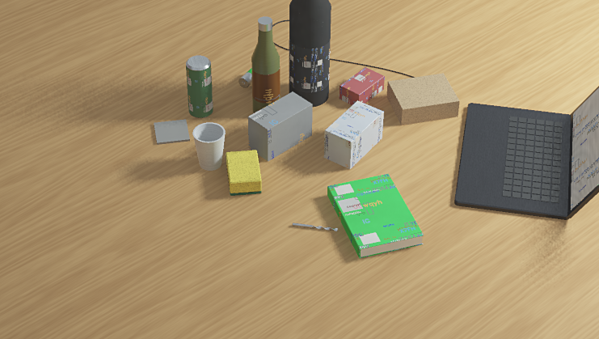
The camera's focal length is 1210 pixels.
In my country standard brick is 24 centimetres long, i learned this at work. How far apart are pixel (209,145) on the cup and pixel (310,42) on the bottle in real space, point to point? 32 centimetres
